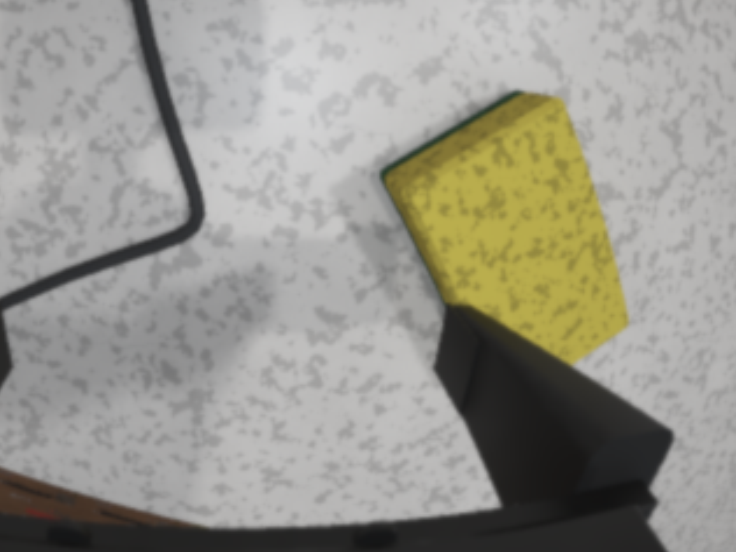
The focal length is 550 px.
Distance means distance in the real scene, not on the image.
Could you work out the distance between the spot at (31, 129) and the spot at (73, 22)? Roughly 1.4 inches.
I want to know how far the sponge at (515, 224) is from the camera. Roughly 6.2 inches.
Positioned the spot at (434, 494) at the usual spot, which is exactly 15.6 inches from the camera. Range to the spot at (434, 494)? 15.6 inches.
